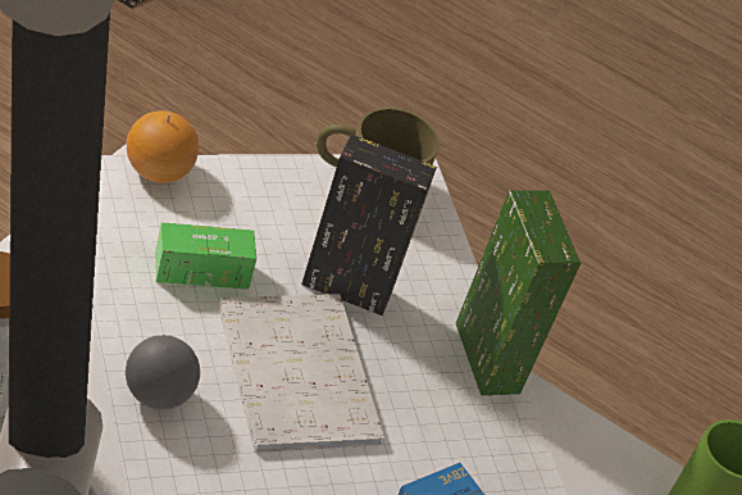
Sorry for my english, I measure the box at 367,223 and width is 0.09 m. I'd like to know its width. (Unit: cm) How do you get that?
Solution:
Physical size ≈ 9.0 cm (given)
There's nothing to calculate: the width is 9.0 cm.
